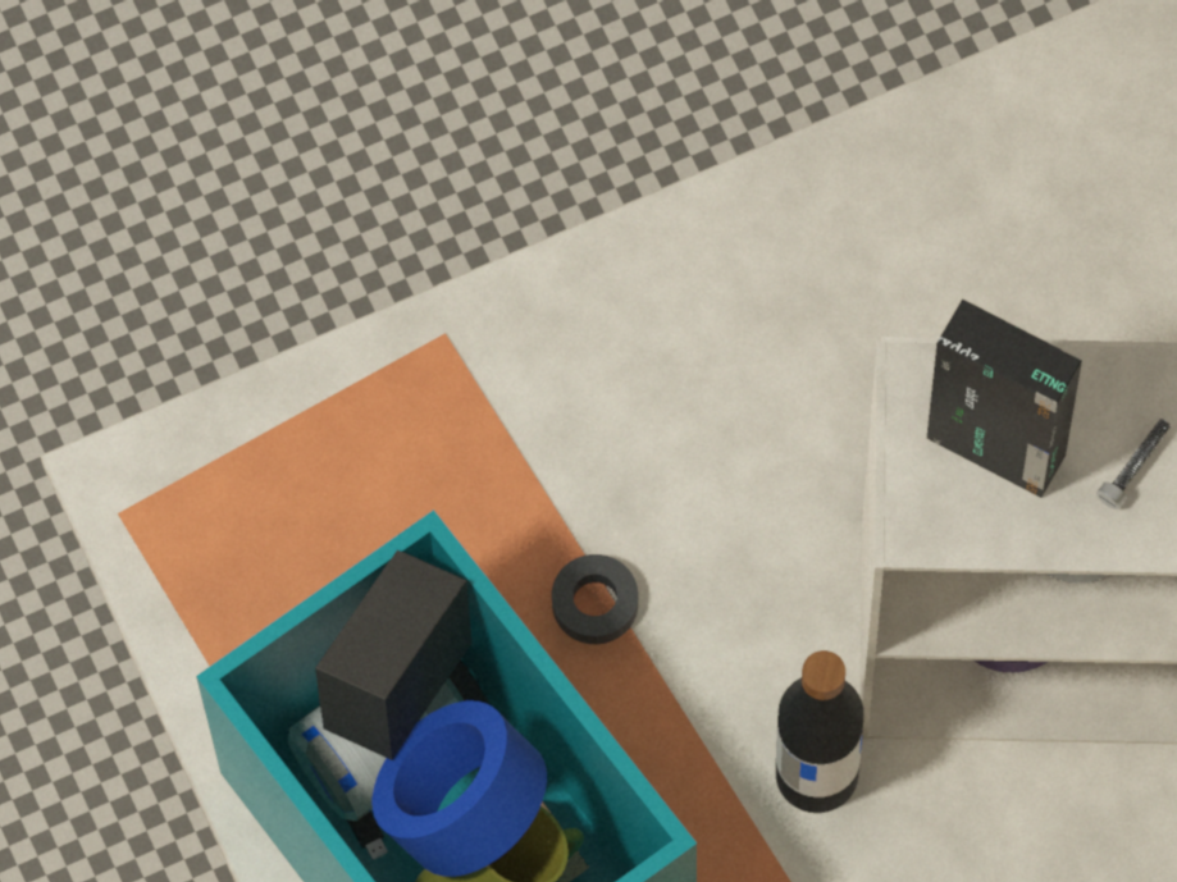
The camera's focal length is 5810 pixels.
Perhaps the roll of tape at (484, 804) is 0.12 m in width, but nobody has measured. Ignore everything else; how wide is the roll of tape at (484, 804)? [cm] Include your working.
Distance from the camera: about 391.7 cm
Endpoints: (404, 847), (516, 731)
Span in the image = sqrt((516 - 404)^2 + (847 - 731)^2) = 161 px
Actual span = distance from the camera * span in the image / focal length = 391.7 * 161 / 5810 = 10.9 cm
